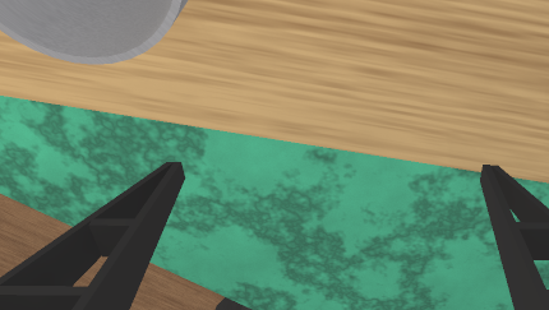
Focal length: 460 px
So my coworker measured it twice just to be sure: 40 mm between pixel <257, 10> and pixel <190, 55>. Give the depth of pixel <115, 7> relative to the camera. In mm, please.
157

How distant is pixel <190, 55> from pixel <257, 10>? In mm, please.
40

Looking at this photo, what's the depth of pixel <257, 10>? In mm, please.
199

